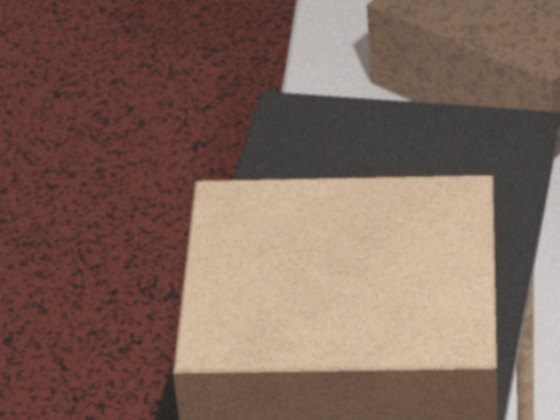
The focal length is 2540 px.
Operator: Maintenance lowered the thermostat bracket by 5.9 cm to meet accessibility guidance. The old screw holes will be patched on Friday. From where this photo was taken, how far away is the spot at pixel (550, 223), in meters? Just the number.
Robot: 1.203
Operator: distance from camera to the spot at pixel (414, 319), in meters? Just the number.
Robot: 0.821
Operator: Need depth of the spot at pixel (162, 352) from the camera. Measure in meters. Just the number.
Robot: 2.039
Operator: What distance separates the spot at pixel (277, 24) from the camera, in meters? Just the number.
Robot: 2.363
